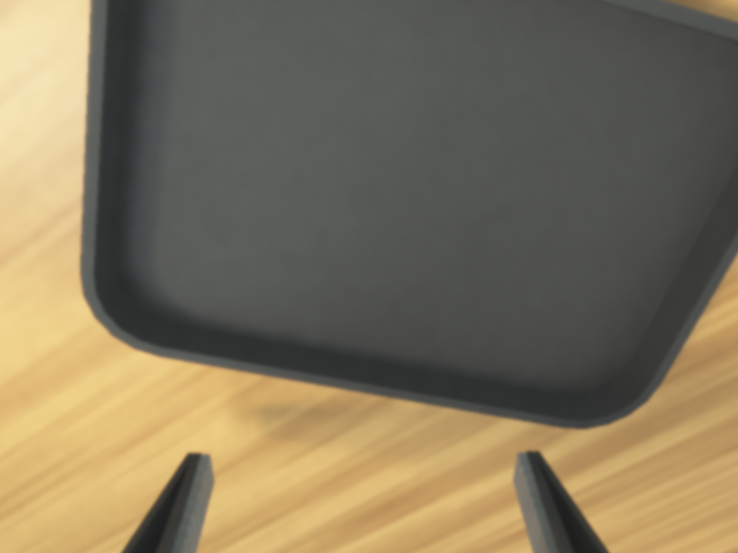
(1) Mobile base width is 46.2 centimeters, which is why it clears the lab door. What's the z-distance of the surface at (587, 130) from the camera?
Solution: 10.6 centimeters
